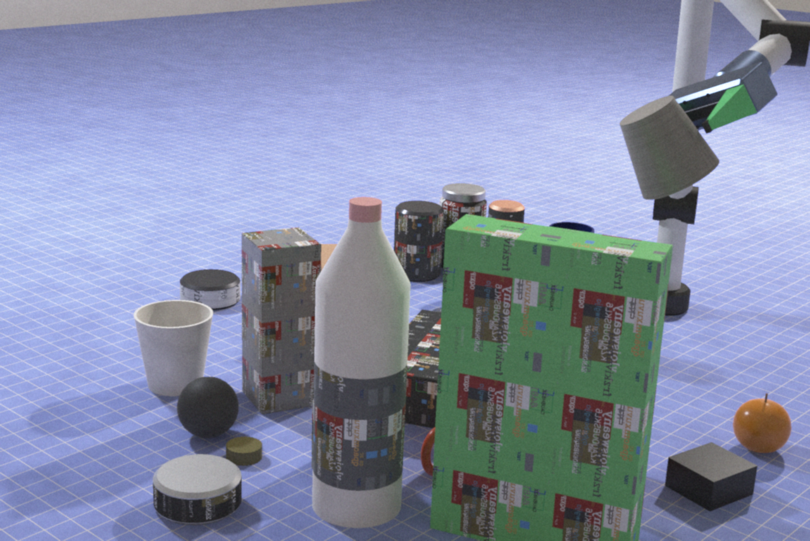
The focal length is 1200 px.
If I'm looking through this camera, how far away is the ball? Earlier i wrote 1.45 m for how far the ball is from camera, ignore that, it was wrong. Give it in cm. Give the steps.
Actual size ≈ 6.5 cm
Edge pixels: (185, 429), (229, 385)
Apparent size = √((229 - 185)² + (429 - 385)²) = 62 px
Depth = focal length · actual size / apparent size = 1200 · 6.5 / 62 = 125.8 cm
